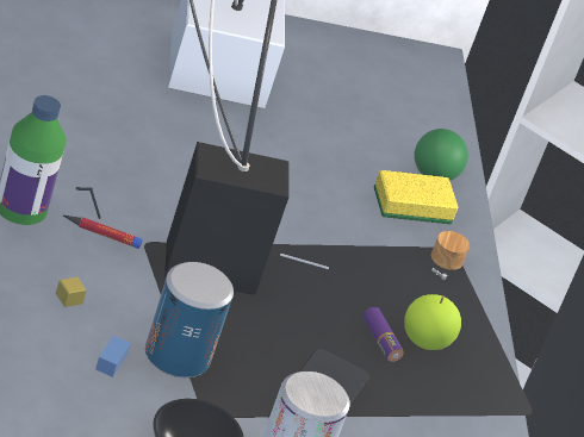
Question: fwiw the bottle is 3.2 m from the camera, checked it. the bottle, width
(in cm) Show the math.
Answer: Distance ~ 320.0 cm (from the question)
Endpoints: (6, 153), (58, 166)
Apparent size = sqrt((58 - 6)**2 + (166 - 153)**2) = 54 px
Focal length ~ 2460 px
Real size = distance * apparent size / focal length = 320.0 * 54 / 2460 = 7.0 cm
